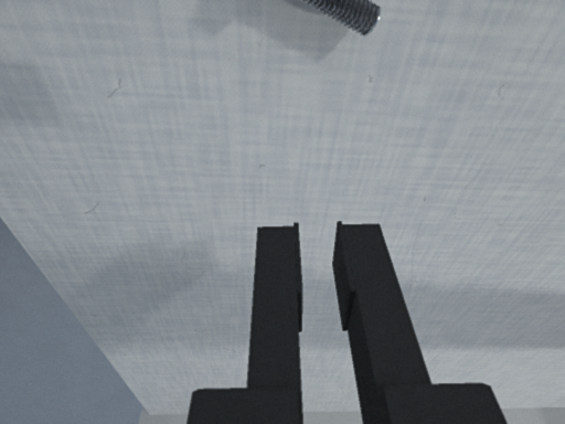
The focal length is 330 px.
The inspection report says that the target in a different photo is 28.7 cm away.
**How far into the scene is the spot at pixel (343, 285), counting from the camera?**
roughly 9.7 cm

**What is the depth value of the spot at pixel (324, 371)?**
roughly 34.6 cm

